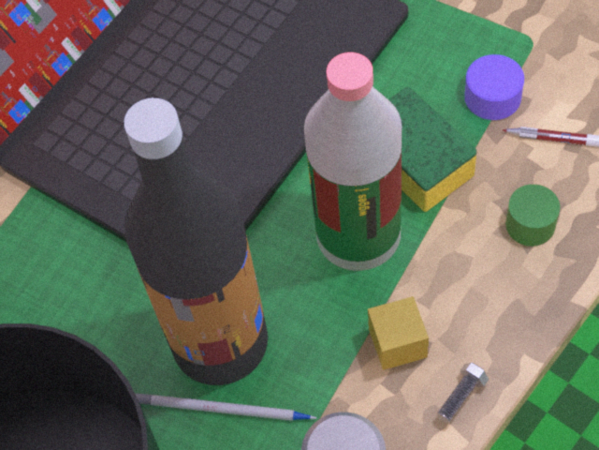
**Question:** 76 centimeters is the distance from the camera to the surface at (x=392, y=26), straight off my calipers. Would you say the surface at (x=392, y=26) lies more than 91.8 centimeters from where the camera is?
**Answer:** no

